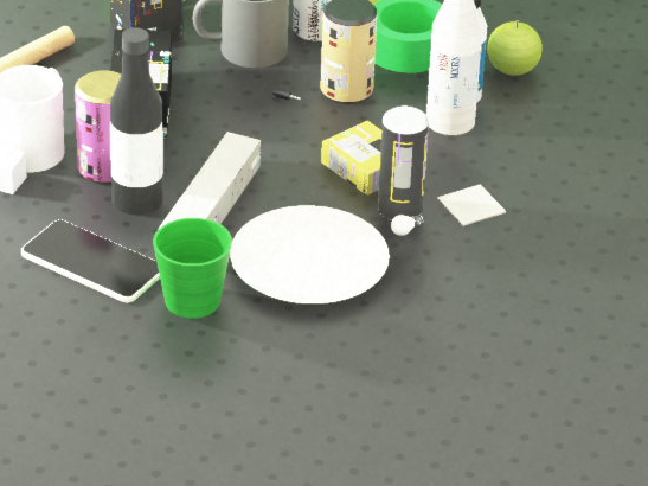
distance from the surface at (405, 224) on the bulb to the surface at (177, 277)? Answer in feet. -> 1 foot
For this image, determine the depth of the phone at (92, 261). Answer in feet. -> 10 feet
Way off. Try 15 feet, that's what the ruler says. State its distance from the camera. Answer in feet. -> 15 feet
